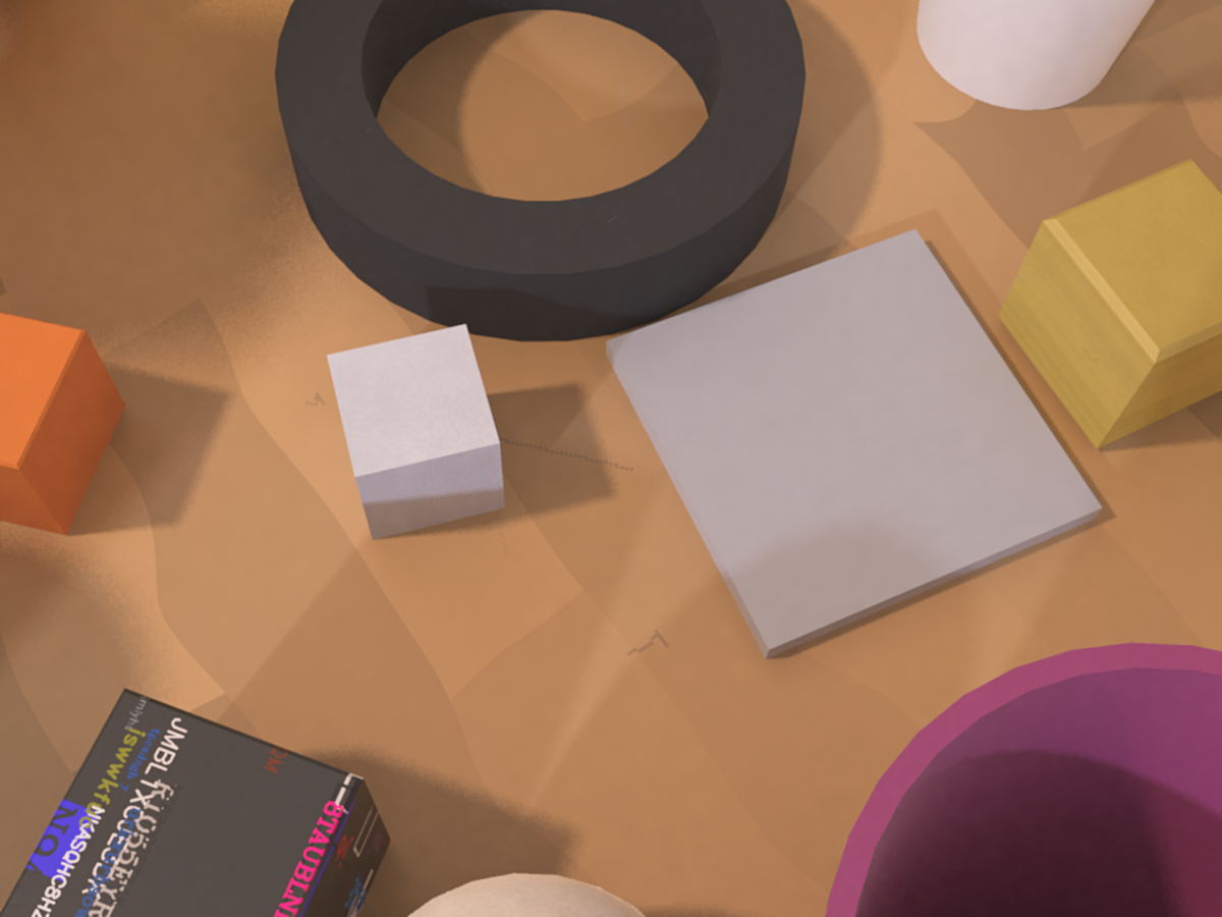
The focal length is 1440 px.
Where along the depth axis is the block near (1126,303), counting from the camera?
approx. 265 mm
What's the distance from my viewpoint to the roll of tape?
approx. 281 mm
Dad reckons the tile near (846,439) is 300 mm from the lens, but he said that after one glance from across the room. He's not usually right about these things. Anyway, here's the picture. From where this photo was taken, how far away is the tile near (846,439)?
approx. 284 mm
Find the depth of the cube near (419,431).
approx. 258 mm
